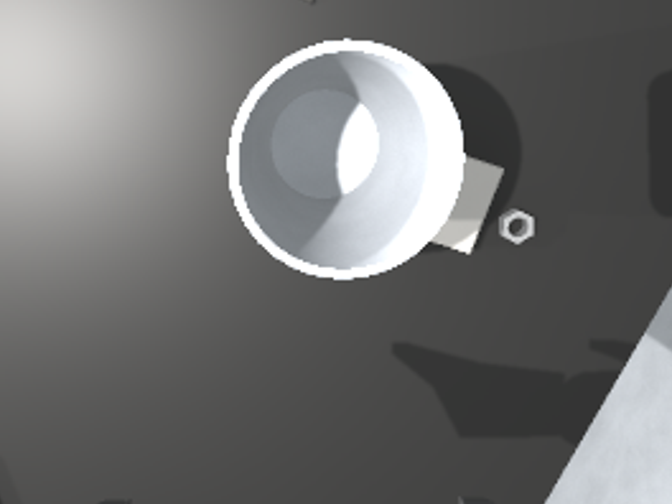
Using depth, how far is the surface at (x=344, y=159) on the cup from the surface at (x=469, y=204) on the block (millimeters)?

Around 55 mm.

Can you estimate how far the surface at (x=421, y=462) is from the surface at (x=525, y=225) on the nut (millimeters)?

Around 123 mm.

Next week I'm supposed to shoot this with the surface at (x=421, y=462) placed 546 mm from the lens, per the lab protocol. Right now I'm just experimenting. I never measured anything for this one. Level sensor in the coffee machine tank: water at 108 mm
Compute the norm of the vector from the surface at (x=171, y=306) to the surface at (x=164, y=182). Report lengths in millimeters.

Around 57 mm.

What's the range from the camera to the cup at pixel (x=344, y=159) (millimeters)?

Around 304 mm.

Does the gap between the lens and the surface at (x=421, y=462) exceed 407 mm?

No.

